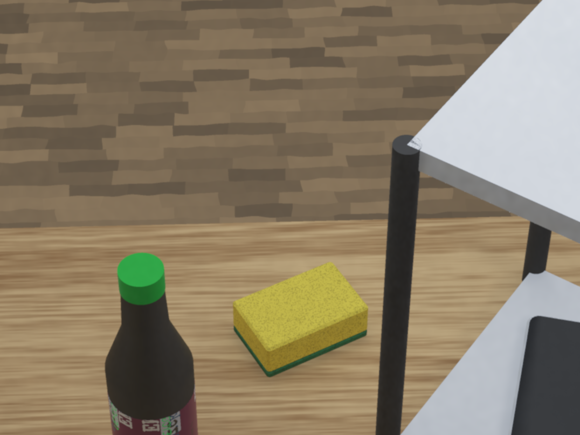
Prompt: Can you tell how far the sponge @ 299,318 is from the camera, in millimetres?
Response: 1312 millimeters

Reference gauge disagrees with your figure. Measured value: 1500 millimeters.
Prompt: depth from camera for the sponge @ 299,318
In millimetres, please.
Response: 1500 millimeters

